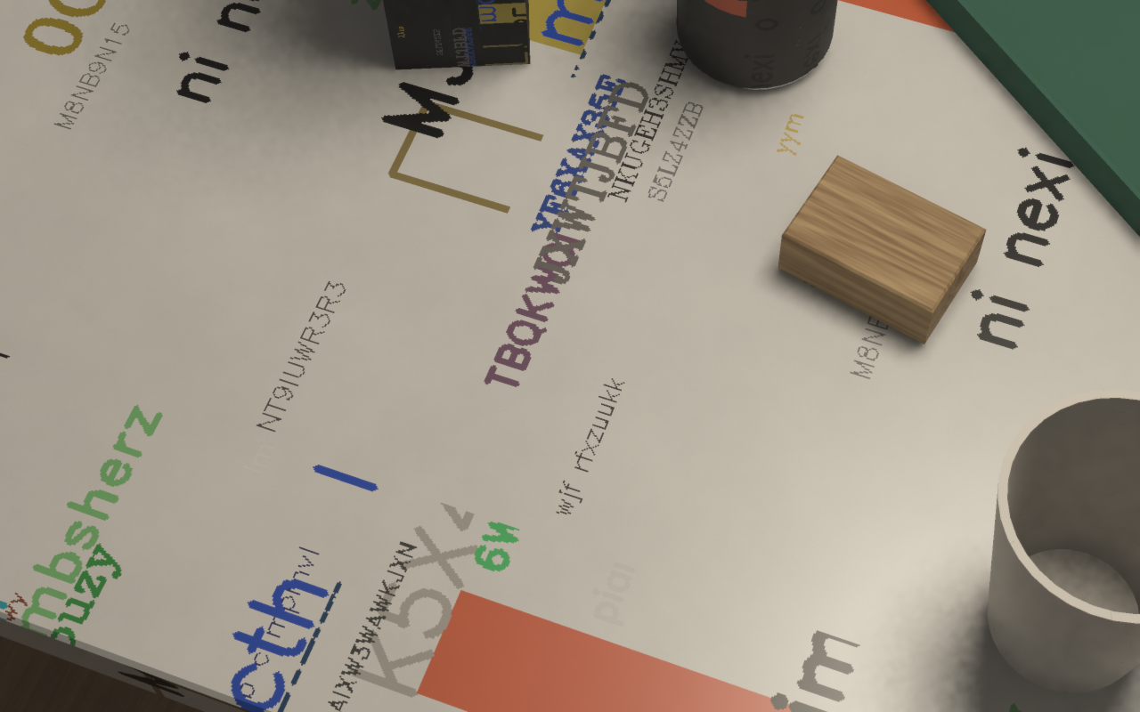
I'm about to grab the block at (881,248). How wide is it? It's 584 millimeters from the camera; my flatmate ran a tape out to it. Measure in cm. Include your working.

Depth = 58.4 cm (your figure)
Opposite edges: (801, 206), (959, 288)
Apparent size = √((959 − 801)² + (288 − 206)²) = 178 px
Focal length ≈ 1990 px
Physical size = depth × apparent size / focal length = 58.4 × 178 / 1990 = 5.2 cm
